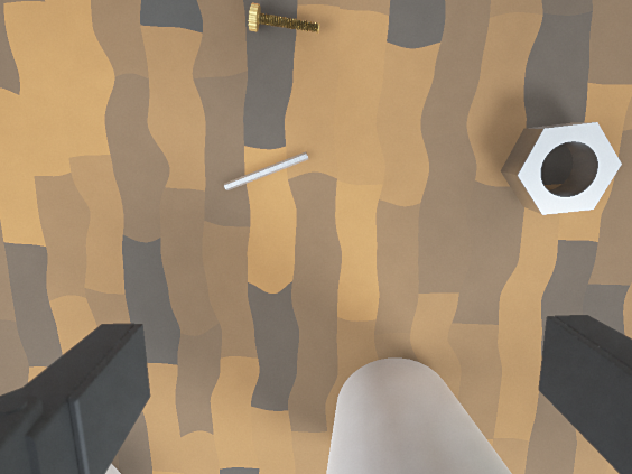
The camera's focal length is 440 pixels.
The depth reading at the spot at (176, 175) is 0.186 m.
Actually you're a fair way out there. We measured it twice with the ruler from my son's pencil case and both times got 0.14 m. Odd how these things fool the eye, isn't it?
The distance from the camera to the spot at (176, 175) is 0.14 m.
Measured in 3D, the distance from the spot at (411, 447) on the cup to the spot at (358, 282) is 0.057 m.
